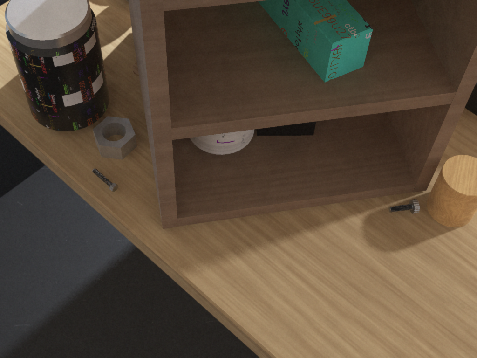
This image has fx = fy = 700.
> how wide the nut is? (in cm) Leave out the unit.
3.9
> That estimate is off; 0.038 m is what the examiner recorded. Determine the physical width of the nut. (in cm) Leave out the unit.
3.8
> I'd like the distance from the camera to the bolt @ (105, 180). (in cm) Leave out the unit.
68.2
